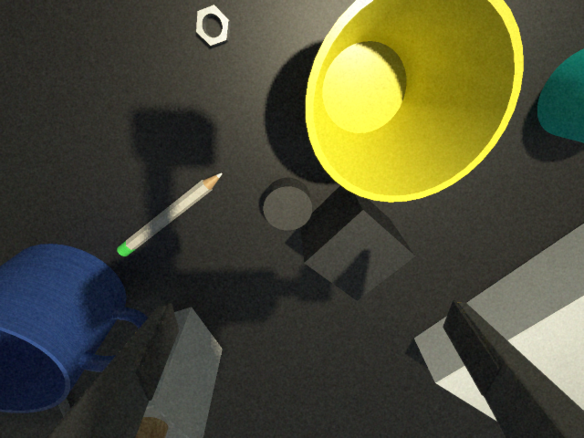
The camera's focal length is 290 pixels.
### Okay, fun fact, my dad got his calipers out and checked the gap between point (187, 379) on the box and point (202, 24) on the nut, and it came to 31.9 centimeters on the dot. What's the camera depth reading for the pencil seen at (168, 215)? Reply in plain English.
It's 27.3 centimeters away.

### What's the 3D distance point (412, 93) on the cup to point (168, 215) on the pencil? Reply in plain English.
Straight line: 23.7 centimeters.

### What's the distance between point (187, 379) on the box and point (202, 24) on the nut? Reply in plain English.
It's 31.9 centimeters.

